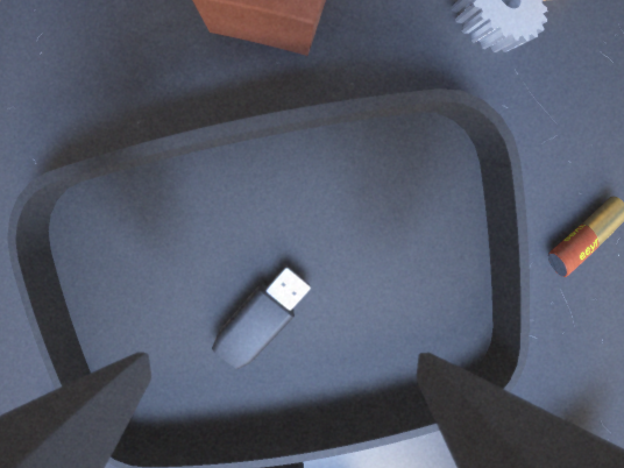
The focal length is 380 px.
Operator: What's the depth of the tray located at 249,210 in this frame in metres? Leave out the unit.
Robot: 0.144
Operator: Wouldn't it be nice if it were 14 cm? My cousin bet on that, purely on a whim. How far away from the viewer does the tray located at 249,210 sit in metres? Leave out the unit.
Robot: 0.144
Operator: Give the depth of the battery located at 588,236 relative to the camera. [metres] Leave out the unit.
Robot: 0.146
